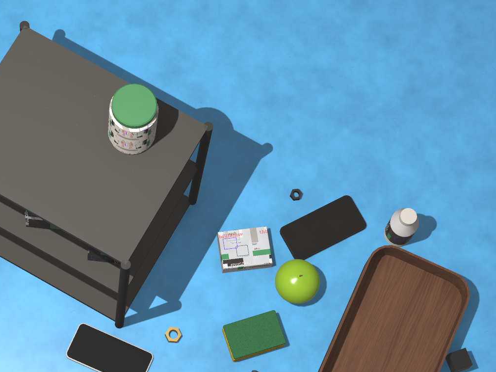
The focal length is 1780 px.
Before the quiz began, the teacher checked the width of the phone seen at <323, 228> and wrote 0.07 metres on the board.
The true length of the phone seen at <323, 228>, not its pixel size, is 0.15 metres.
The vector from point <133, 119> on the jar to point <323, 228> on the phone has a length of 0.63 metres.
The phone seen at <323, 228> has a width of 0.07 metres.
